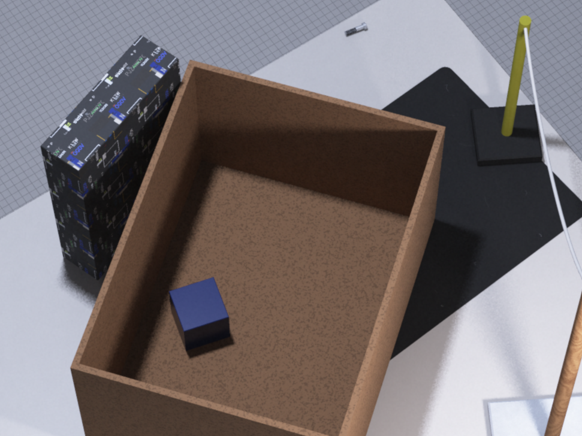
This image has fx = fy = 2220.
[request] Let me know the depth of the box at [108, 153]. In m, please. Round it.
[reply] 2.4 m
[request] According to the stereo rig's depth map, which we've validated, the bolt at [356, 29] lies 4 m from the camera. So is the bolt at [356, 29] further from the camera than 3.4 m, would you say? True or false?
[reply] True
